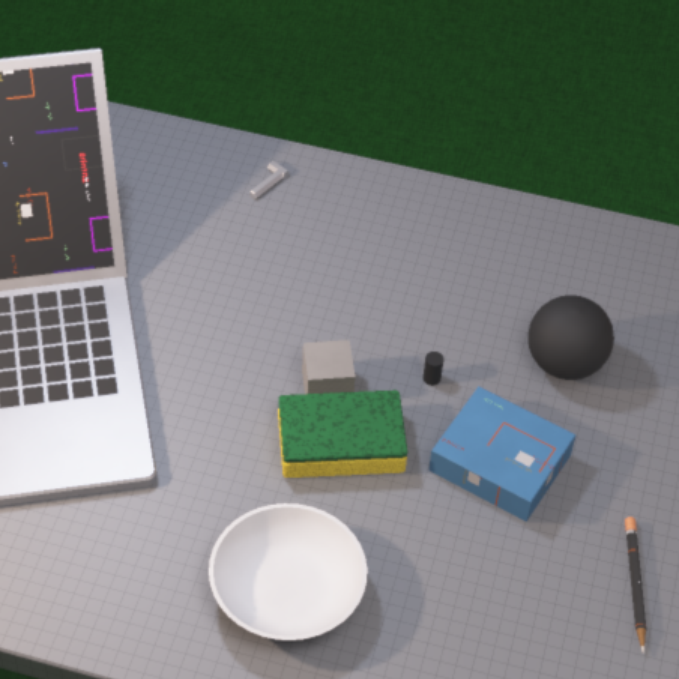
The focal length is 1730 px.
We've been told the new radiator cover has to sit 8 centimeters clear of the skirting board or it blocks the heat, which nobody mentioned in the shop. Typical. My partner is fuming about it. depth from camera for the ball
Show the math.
Real span ≈ 6.5 cm
Edge pixels: (528, 337), (613, 337)
Span in pixels = 613 − 528 = 85 px
Depth = focal length × real span / span in pixels = 1730 × 6.5 / 85 = 132.3 cm
